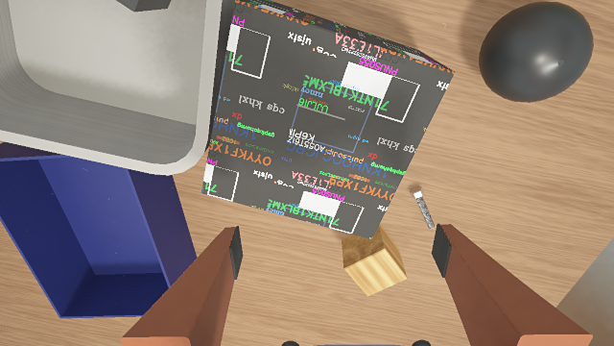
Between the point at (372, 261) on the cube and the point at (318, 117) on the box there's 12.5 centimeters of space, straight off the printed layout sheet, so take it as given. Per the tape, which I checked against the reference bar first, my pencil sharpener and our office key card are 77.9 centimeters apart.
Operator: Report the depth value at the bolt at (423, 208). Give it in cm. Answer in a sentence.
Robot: It's 24.7 centimeters away.
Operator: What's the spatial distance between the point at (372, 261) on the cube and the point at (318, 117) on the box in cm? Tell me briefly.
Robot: Straight line: 12.5 centimeters.
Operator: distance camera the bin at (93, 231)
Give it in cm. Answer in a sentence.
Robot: That's 27.4 centimeters.
